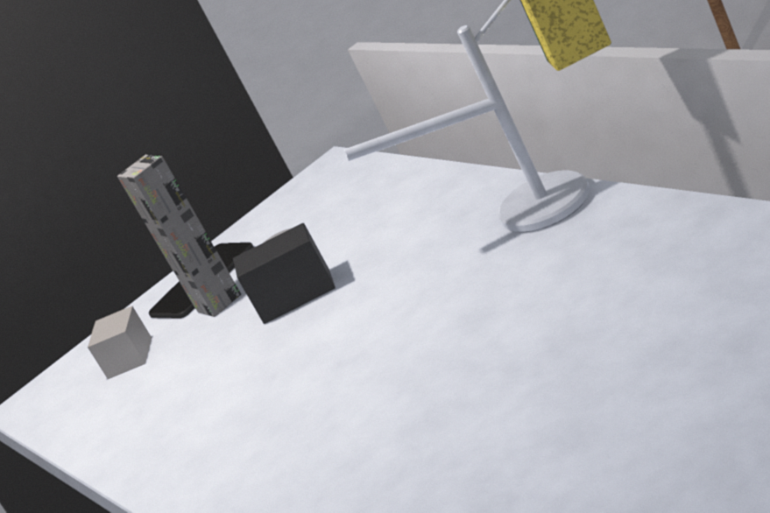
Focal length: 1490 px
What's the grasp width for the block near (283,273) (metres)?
0.1 m
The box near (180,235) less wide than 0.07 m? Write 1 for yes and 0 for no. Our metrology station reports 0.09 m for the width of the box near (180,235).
0
